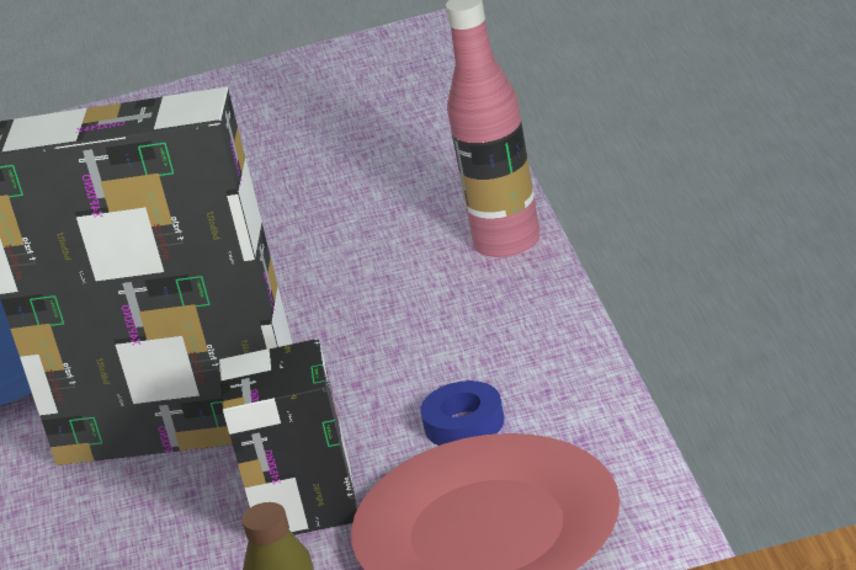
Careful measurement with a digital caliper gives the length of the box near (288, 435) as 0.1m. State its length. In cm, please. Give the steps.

Physical span ≈ 10.0 cm, as given
So the length is 10.0 cm.
